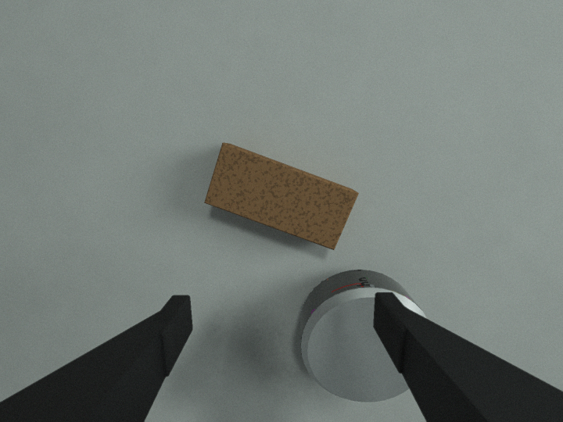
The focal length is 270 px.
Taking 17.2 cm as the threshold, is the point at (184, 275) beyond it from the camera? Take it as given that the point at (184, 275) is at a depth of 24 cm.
yes

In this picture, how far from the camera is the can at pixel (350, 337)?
approximately 19.8 cm

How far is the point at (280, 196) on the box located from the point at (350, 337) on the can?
approximately 11.7 cm

